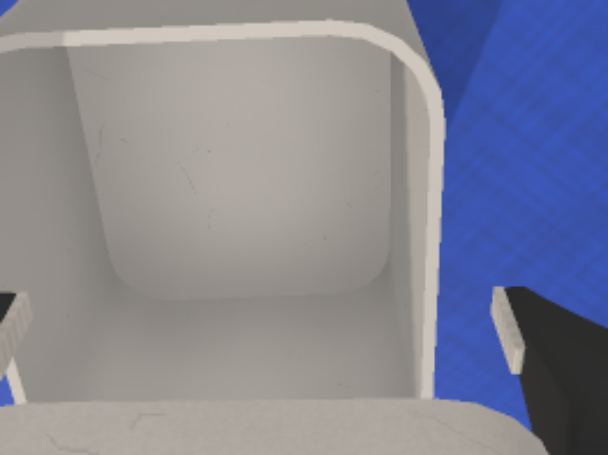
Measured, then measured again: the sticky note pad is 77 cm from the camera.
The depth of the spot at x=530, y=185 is 24.6 cm.
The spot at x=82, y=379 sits 22 cm from the camera.
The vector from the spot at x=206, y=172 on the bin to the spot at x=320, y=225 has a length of 3.9 cm.
